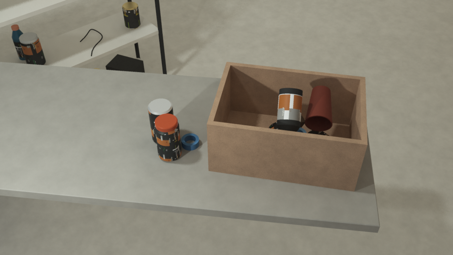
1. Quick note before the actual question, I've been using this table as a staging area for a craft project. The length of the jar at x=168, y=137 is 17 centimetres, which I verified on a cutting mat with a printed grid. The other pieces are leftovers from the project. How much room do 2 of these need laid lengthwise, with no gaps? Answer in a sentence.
That would be 34 centimetres.
